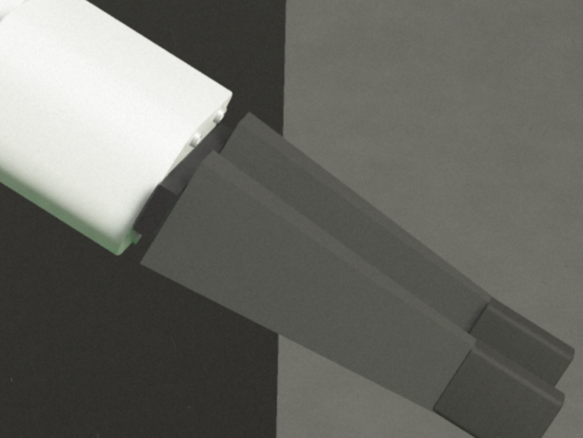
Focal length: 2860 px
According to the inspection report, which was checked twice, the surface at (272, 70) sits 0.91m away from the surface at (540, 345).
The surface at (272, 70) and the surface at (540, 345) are 0.91m apart.
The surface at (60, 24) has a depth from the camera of 1.01m.
